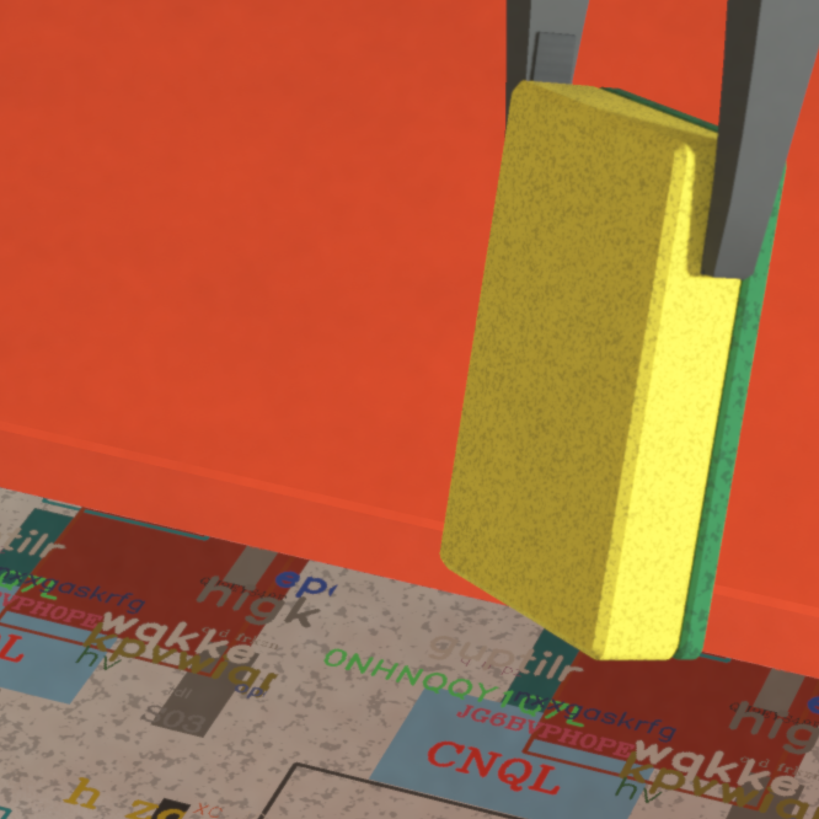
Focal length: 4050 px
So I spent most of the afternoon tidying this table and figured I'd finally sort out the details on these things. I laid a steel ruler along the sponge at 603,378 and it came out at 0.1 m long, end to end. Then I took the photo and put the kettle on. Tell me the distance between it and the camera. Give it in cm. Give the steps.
Actual size ≈ 10.0 cm, as given
Opposite edges: (561, 637), (654, 103)
Size in pixels = √((654 - 561)² + (637 - 103)²) = 542 px
Depth = focal length × actual size / size in pixels = 4050 × 10.0 / 542 = 74.7 cm
